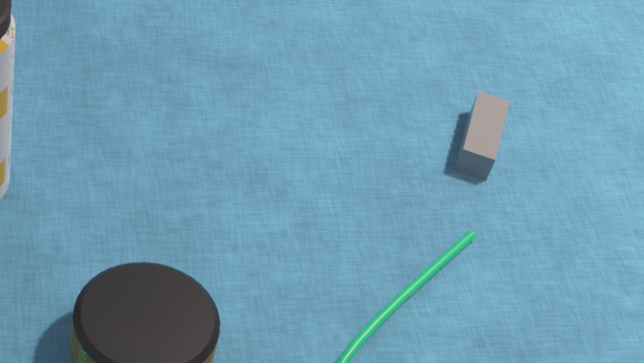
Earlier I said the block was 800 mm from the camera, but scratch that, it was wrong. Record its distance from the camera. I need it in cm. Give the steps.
True size ≈ 2.6 cm
Edges: (464, 130), (499, 140)
Apparent size = √((499 - 464)² + (140 - 130)²) = 36 px
Focal length ≈ 1300 px
Distance = focal length · true size / apparent size = 1300 · 2.6 / 36 = 93.9 cm
